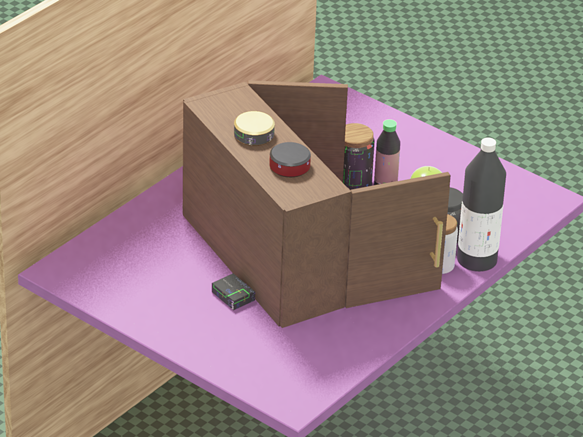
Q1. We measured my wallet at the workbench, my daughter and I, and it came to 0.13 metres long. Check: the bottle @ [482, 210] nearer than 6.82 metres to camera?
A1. Yes.

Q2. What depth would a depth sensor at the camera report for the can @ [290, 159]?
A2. Its depth is about 4.96 metres.

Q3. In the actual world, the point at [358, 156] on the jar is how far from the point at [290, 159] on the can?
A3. About 0.44 metres apart.

